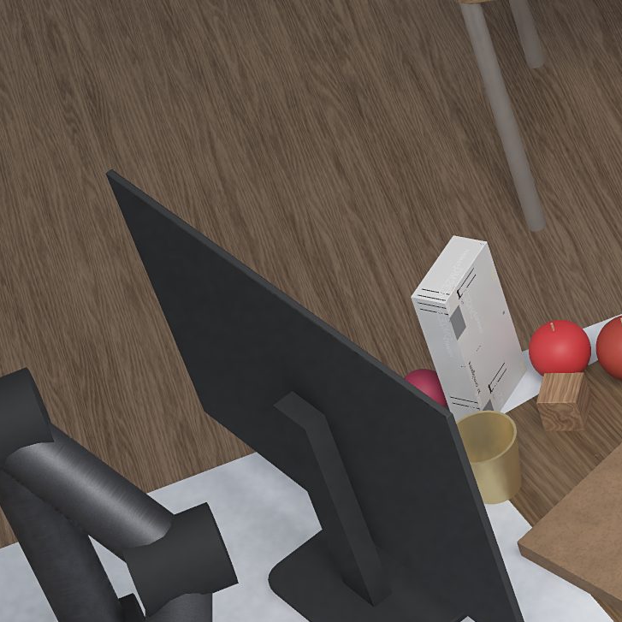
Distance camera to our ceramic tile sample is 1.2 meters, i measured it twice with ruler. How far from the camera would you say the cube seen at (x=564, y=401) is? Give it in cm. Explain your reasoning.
Real span ≈ 6.3 cm
Edges: (536, 402), (591, 402)
Apparent span = 591 − 536 = 55 px
Focal length ≈ 3400 px
Distance = focal length × real span / apparent span = 3400 × 6.3 / 55 = 389.5 cm
